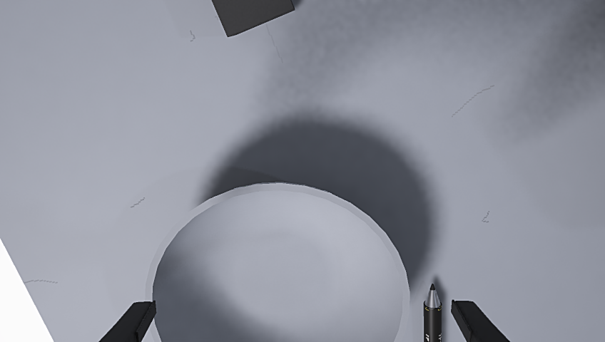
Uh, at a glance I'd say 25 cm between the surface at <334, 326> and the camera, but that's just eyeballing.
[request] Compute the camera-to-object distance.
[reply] 24 cm
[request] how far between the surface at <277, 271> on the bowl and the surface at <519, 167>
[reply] 12.1 cm
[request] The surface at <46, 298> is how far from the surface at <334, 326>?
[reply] 14.2 cm
